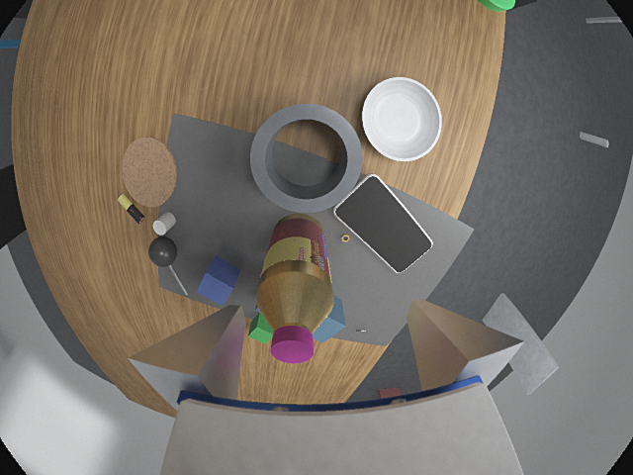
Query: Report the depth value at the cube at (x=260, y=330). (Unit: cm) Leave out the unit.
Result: 33.2
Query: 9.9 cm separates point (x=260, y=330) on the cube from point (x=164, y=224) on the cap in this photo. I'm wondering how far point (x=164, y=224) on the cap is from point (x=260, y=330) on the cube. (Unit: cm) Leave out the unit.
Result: 9.9
